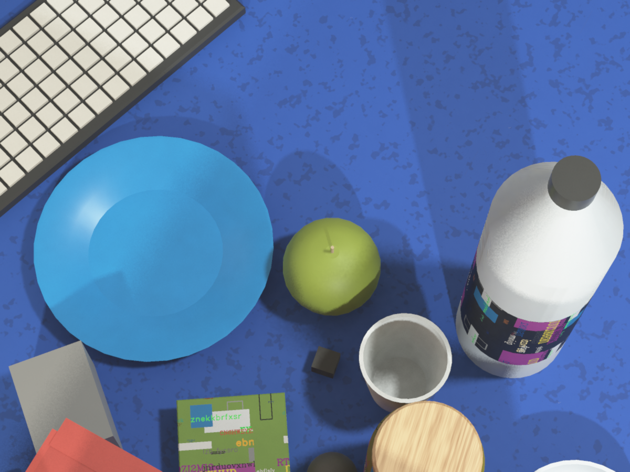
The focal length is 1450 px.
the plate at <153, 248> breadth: 0.192 m
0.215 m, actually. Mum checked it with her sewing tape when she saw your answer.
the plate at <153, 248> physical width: 0.215 m
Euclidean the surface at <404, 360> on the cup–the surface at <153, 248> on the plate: 0.251 m
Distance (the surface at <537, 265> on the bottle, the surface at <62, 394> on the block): 0.419 m
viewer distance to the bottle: 1.036 m
